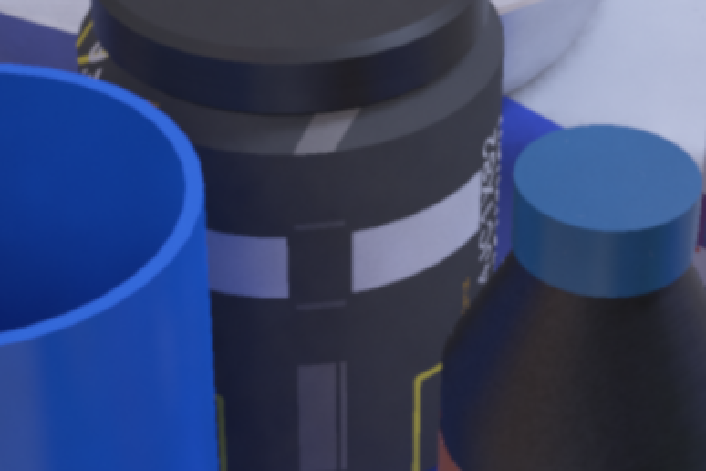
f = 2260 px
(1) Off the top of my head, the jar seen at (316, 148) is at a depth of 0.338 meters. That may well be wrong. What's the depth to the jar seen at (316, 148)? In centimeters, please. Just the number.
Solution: 43
